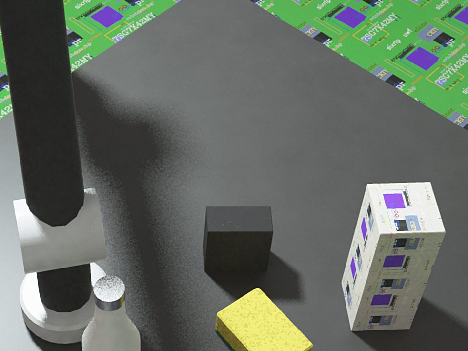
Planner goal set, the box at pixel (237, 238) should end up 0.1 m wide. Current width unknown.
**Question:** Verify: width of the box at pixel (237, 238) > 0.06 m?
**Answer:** Yes.

